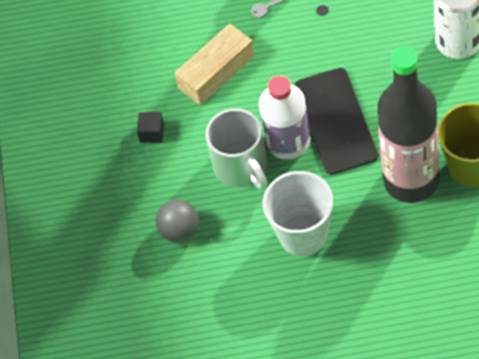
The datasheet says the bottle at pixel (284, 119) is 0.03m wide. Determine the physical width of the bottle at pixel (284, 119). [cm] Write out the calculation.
Physical size ≈ 3.0 cm (your figure)
Answer: 3.0 cm
